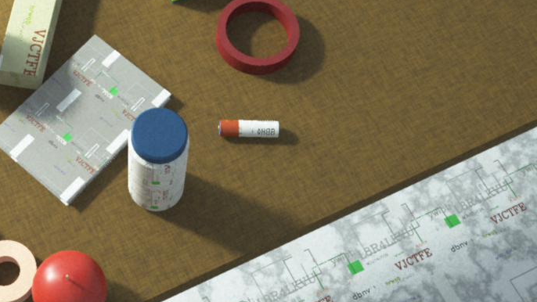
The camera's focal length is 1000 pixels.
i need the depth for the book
1114 mm
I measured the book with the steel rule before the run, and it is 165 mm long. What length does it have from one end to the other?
165 mm
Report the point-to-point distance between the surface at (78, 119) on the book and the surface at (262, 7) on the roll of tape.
247 mm
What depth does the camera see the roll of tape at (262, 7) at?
1125 mm
